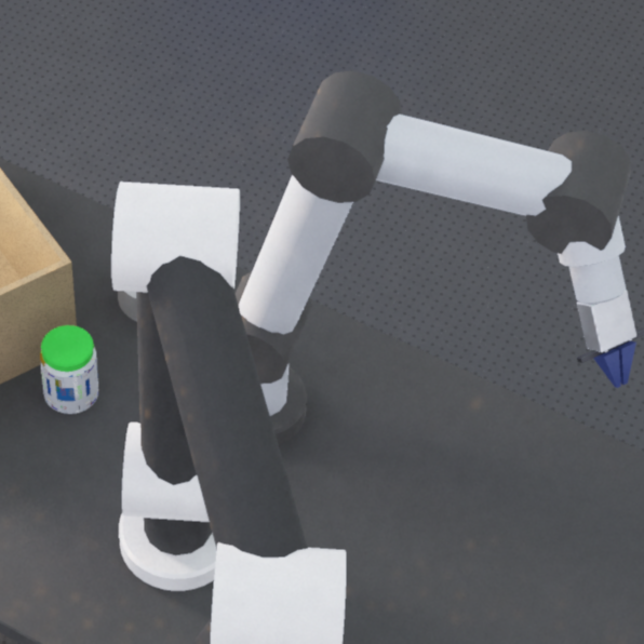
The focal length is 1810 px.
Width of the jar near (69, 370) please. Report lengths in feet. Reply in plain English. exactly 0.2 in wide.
That 0.2 in doesn't fit this picture. I'd estimate 0.2 feet.
